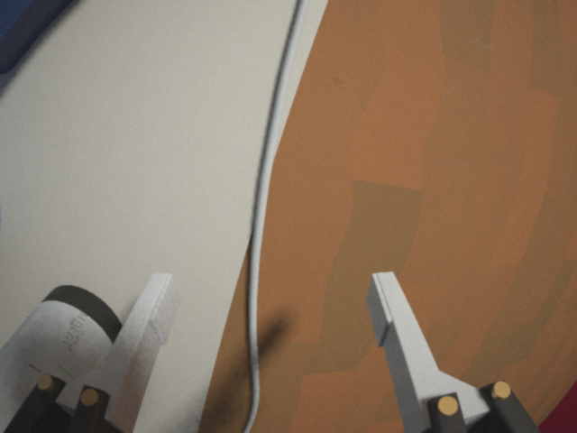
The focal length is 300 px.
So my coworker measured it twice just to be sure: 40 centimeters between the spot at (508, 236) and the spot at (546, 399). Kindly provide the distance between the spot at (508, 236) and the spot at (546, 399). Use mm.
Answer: 400
